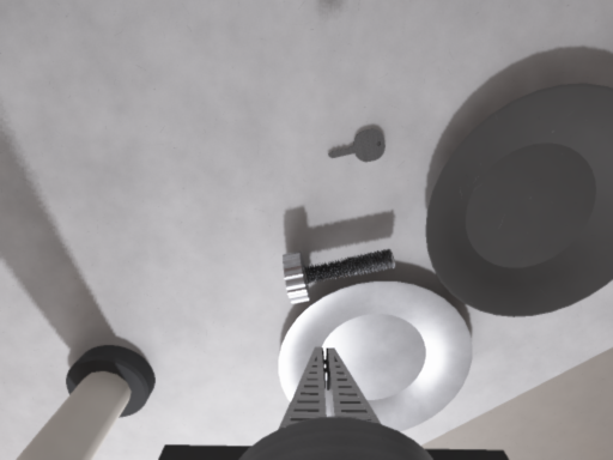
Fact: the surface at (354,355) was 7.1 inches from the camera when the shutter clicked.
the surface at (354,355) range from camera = 7.1 inches
